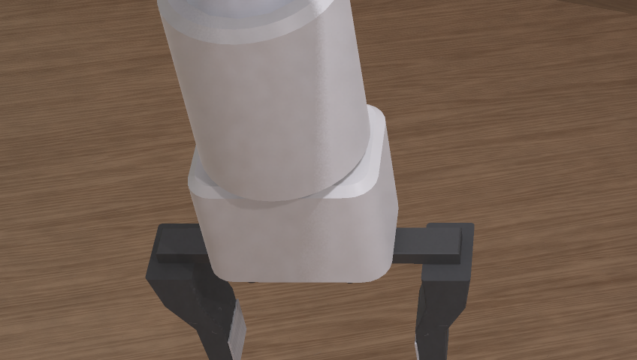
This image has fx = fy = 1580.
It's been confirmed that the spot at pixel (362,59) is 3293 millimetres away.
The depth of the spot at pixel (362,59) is 3293 millimetres.
